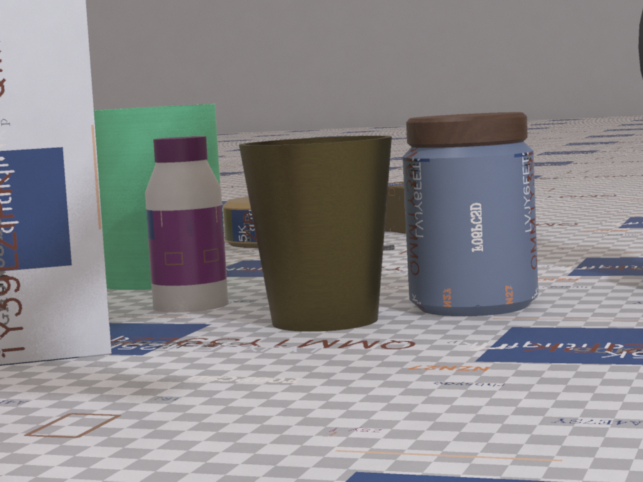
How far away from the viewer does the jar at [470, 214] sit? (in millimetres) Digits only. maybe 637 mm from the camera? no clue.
671
